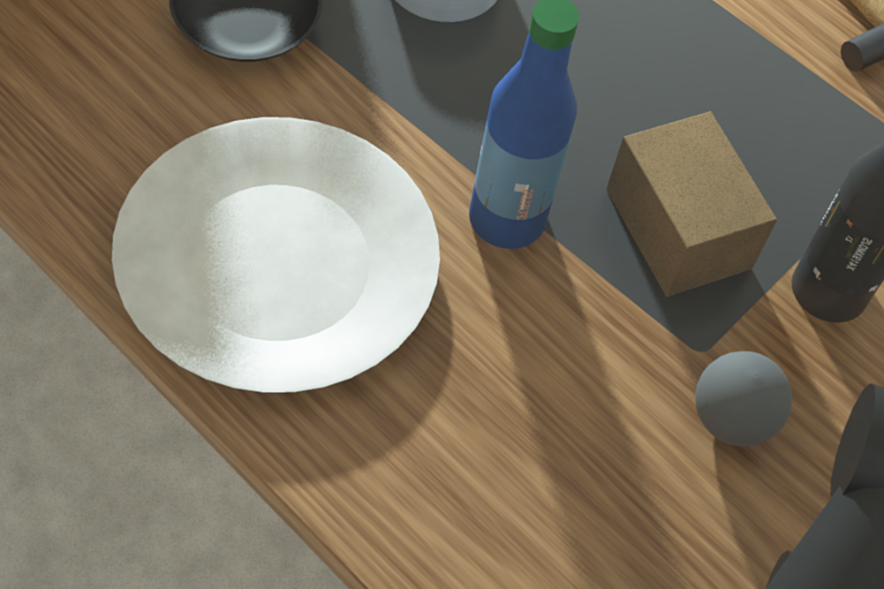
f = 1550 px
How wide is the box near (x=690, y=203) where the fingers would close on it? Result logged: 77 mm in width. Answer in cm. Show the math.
Actual span ≈ 7.7 cm, as given
There's nothing to calculate: the width is 7.7 cm.
